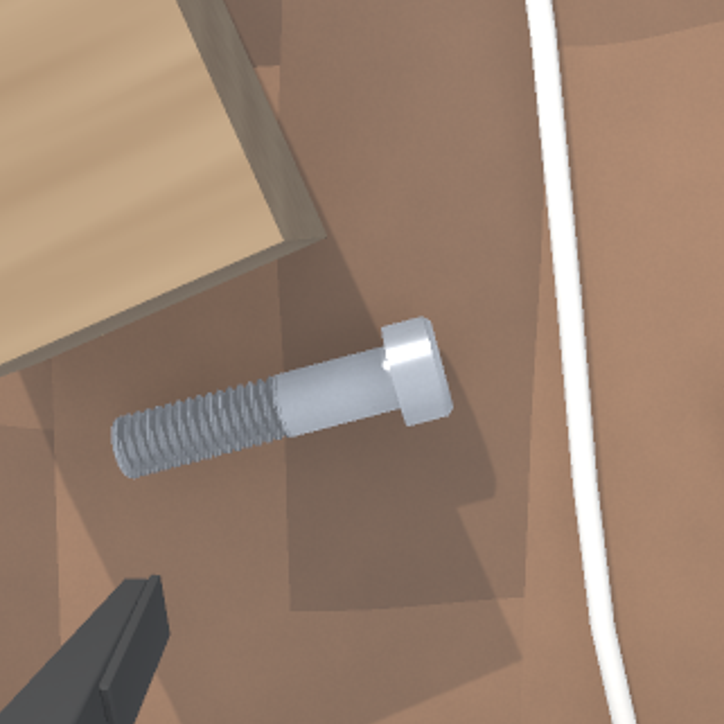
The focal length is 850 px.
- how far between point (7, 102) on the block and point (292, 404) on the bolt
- 69 mm.
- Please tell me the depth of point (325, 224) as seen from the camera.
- 161 mm.
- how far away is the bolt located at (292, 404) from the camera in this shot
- 151 mm.
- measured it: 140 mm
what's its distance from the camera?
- 140 mm.
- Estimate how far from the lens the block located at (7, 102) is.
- 93 mm.
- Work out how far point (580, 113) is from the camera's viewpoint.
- 144 mm.
